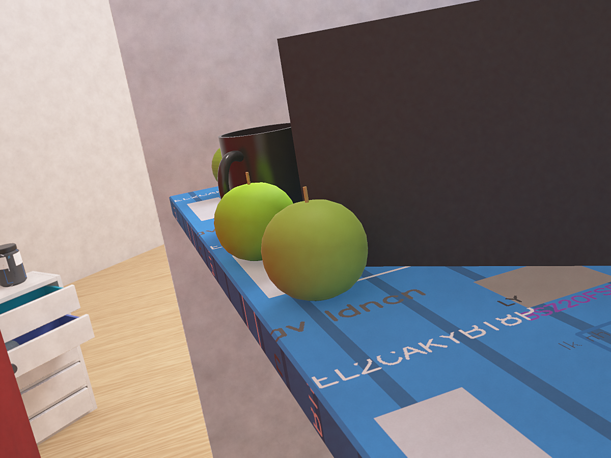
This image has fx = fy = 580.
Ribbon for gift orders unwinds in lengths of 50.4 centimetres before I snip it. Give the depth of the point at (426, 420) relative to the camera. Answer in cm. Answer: Approx. 24 centimetres
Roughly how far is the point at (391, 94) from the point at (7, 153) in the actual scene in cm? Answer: Approx. 298.8 centimetres
